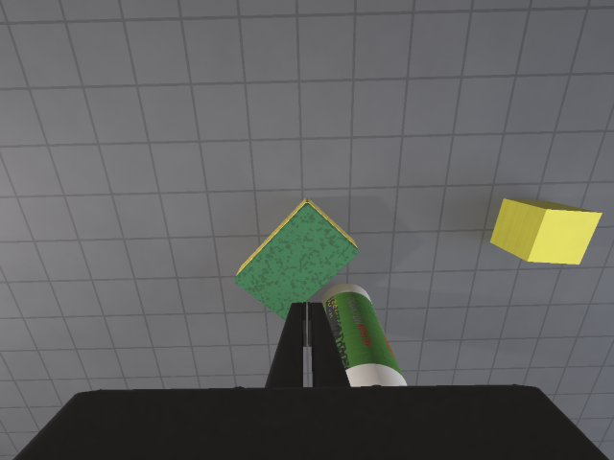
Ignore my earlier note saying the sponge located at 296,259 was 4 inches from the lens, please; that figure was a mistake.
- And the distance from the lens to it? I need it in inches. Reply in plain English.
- The depth of the sponge located at 296,259 is 8.1 inches.
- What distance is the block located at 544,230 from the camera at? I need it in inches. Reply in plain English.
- Along the camera's viewing axis, the block located at 544,230 is 7.3 inches out.
